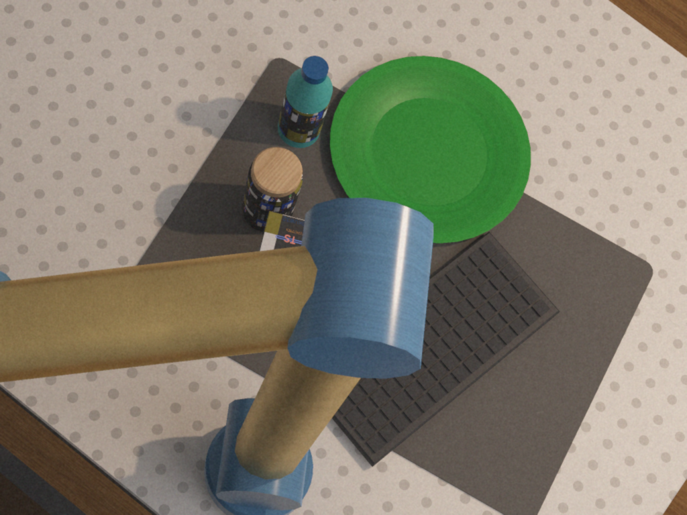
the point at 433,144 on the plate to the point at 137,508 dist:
103.7 cm.
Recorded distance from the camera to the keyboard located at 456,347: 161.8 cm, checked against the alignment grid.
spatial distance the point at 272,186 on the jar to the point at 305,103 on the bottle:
11.5 cm.
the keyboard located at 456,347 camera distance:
161.8 cm.
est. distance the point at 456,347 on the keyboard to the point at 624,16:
53.6 cm.
